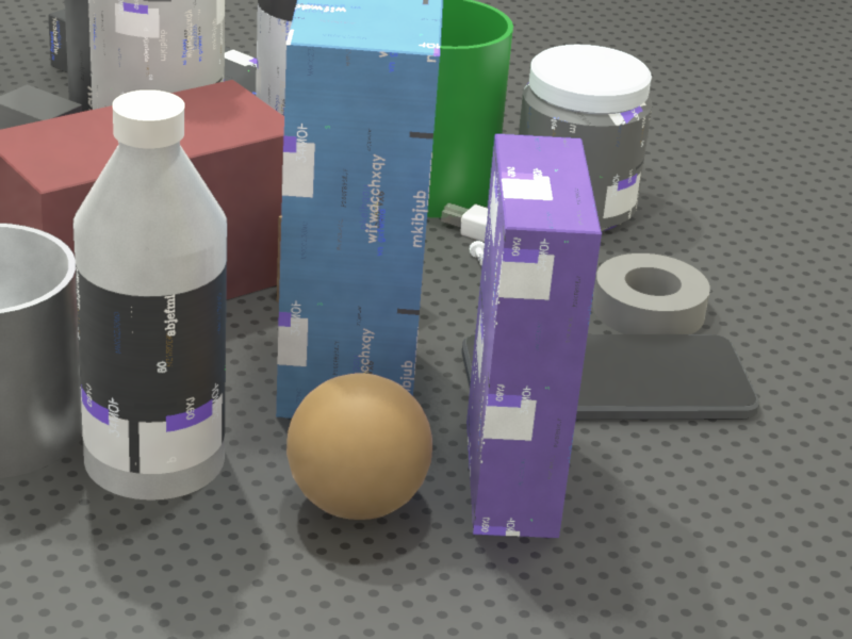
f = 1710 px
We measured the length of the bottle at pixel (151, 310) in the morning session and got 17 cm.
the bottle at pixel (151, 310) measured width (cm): 5.8
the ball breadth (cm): 5.8
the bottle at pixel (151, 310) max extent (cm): 17
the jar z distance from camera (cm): 89.4
